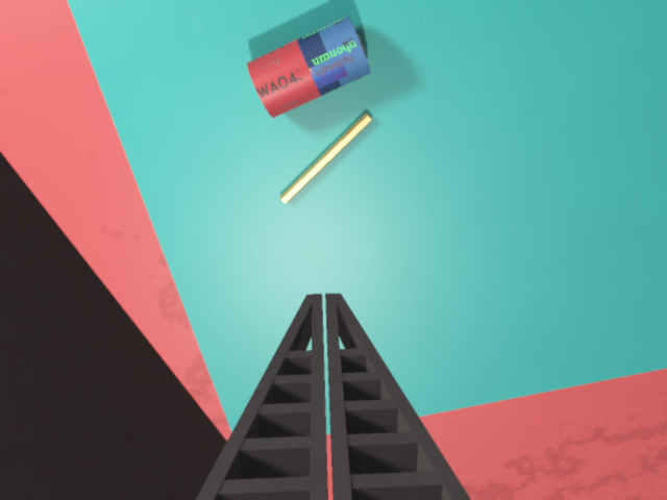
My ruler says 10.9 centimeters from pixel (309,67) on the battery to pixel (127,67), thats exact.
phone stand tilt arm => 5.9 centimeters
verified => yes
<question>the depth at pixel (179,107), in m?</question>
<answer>Pixel (179,107) is at a depth of 0.321 m.</answer>
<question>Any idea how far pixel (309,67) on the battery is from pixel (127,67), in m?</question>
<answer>As the crow flies, pixel (309,67) on the battery to pixel (127,67) is 0.109 m.</answer>
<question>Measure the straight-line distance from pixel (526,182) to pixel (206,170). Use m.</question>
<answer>The Euclidean distance from pixel (526,182) to pixel (206,170) measures 0.207 m.</answer>
